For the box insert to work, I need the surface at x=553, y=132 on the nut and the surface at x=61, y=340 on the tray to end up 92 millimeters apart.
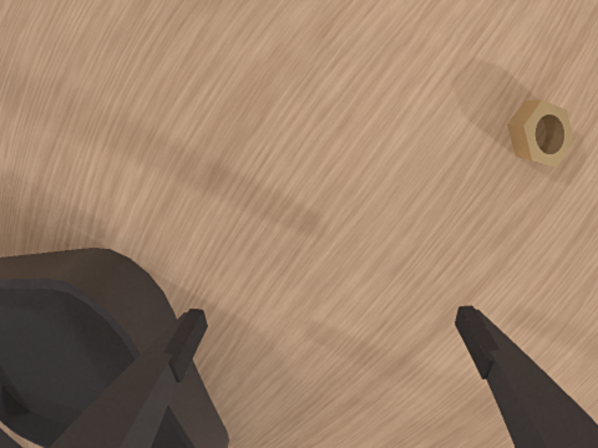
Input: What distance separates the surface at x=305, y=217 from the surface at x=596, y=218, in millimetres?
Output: roughly 156 millimeters
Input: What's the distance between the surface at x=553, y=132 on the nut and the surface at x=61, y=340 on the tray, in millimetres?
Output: I get 306 millimeters.
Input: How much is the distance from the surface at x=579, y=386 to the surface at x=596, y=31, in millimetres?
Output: ~247 millimeters
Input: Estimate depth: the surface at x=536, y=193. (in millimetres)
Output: Estimated at 120 millimeters.
